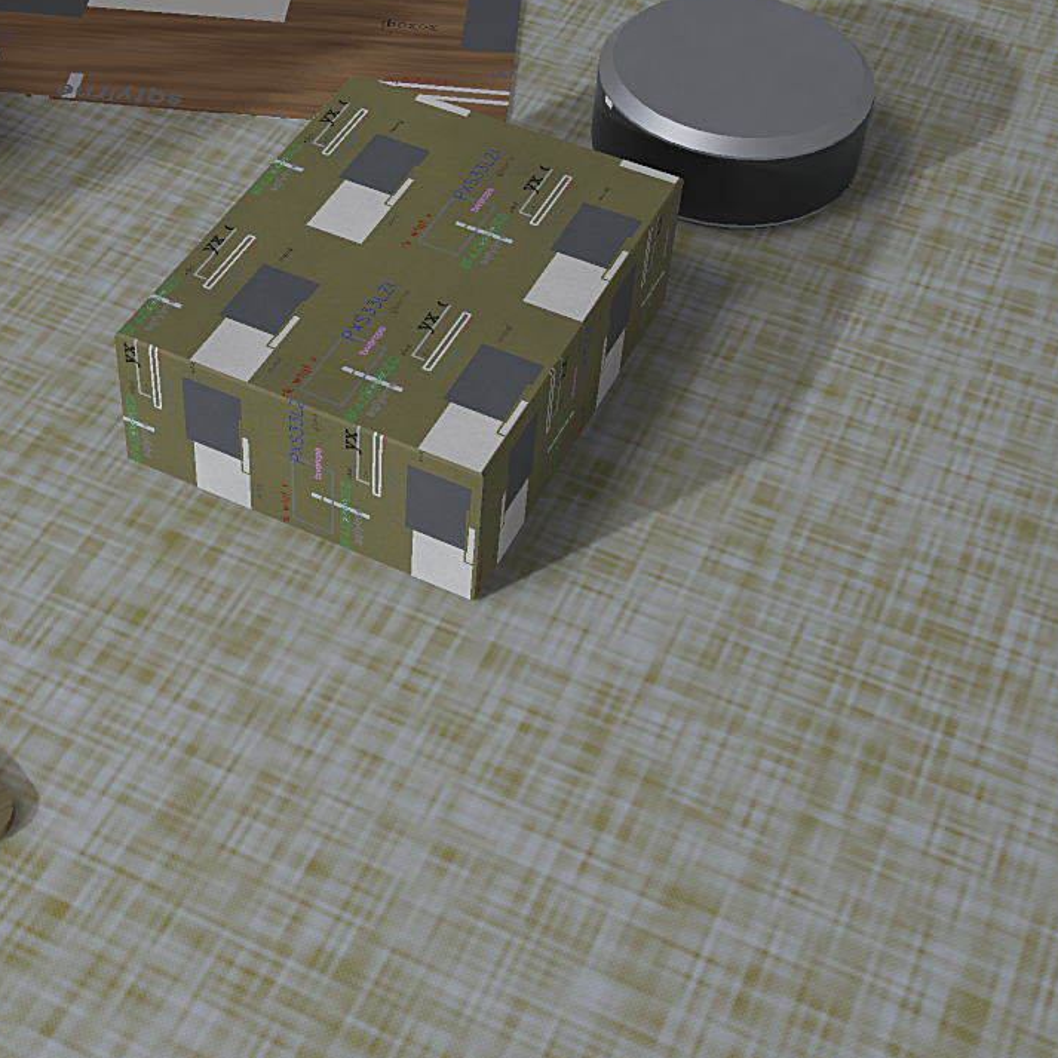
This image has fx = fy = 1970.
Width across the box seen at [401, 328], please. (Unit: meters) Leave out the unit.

0.118

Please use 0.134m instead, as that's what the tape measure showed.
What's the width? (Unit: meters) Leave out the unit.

0.134

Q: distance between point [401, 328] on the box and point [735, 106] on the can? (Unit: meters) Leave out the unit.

0.174

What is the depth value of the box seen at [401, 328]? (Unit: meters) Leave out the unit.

0.574

